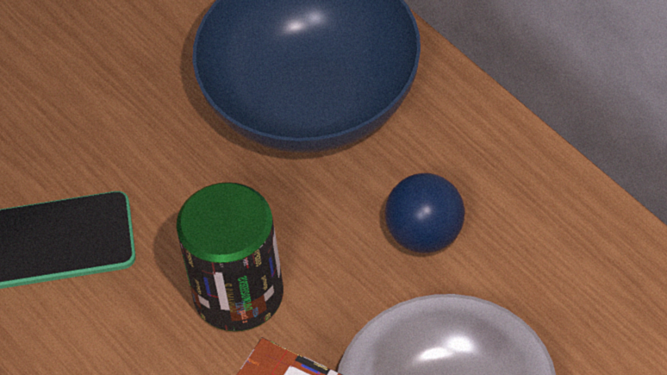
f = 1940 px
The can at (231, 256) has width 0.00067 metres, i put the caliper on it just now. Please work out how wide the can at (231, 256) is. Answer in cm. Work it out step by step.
0.00067 metres can't be right, so I'll go by the picture.
Distance from the camera ≈ 149.5 cm
Edges: (185, 265), (276, 247)
Size in pixels = √((276 - 185)² + (265 - 247)²) = 93 px
True size = distance from the camera × size in pixels / focal length = 149.5 × 93 / 1940 = 7.2 cm
